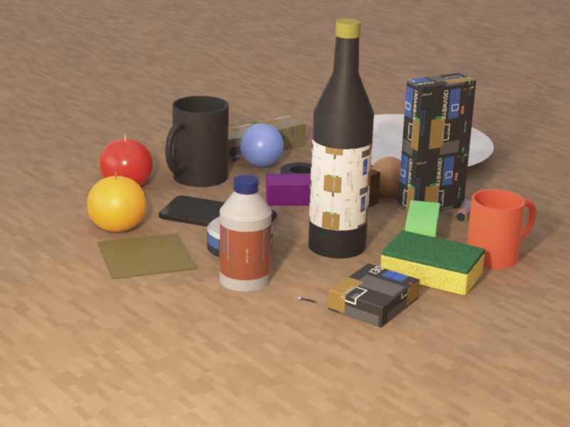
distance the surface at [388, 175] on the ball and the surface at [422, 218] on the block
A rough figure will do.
15cm
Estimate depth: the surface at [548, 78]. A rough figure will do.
224cm
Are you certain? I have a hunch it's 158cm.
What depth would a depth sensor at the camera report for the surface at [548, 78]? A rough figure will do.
224cm
